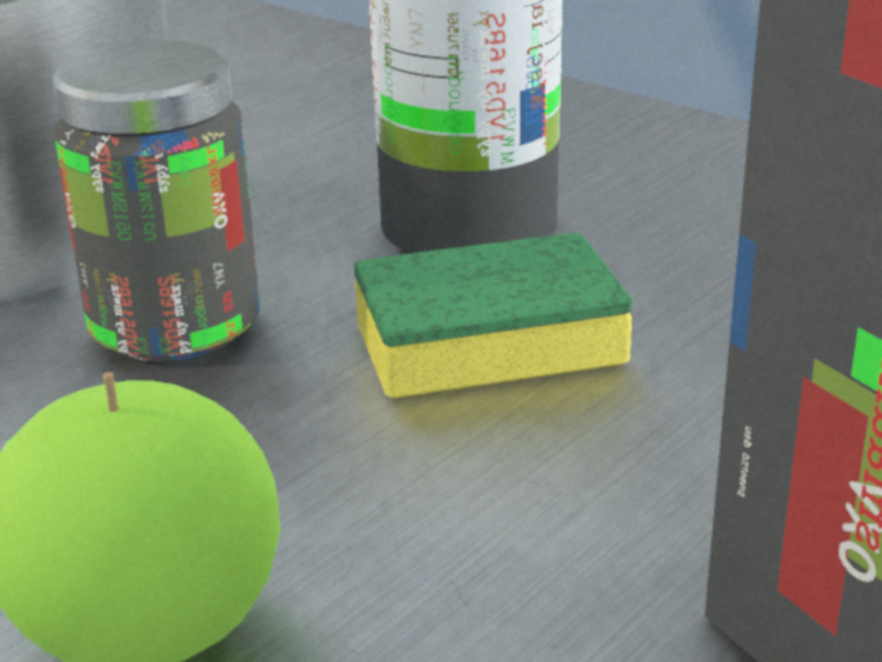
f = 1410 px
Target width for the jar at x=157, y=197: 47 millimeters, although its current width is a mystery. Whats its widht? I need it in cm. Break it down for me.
Distance ≈ 49.2 cm
Edges: (67, 215), (247, 185)
Size in pixels = √((247 - 67)² + (215 - 185)²) = 182 px
Real size = distance × size in pixels / focal length = 49.2 × 182 / 1410 = 6.4 cm
